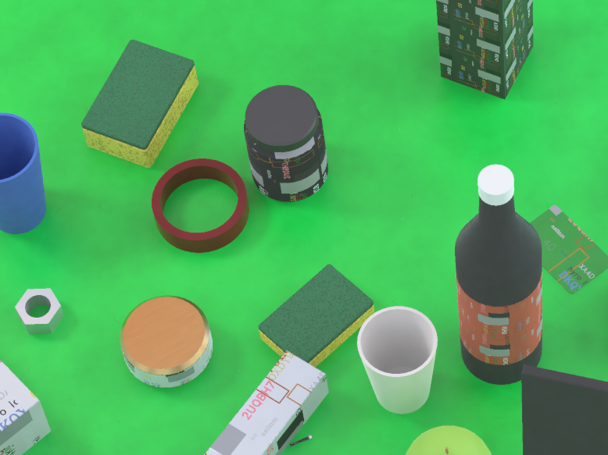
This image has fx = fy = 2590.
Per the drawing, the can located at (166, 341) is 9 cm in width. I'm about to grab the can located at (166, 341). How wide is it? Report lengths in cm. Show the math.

Actual size = 9.0 cm, as given
There's nothing to calculate: the width is 9.0 cm.
